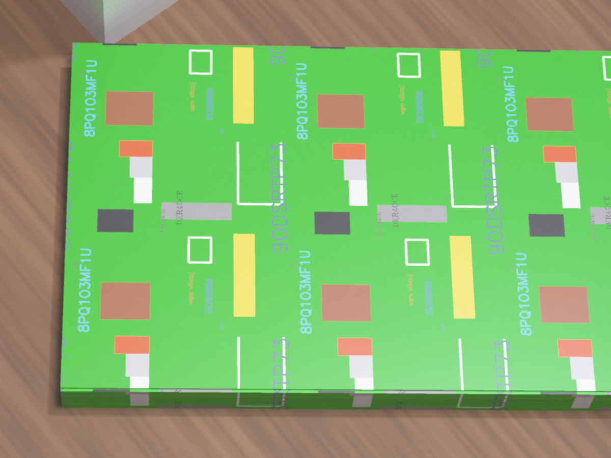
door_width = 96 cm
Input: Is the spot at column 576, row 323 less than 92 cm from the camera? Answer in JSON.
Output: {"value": true}
